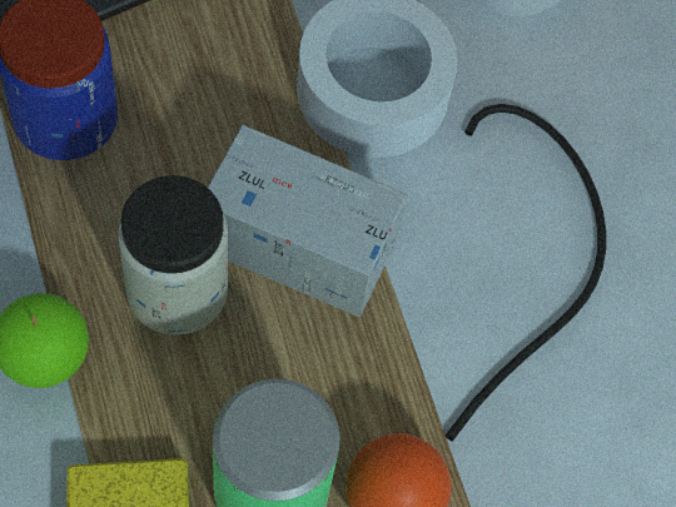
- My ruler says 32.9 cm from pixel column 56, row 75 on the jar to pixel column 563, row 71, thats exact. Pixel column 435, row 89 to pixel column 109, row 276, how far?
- Going straight from pixel column 435, row 89 to pixel column 109, row 276 covers 22.1 cm.
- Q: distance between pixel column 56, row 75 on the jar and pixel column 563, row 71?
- The Euclidean distance from pixel column 56, row 75 on the jar to pixel column 563, row 71 measures 32.9 cm.
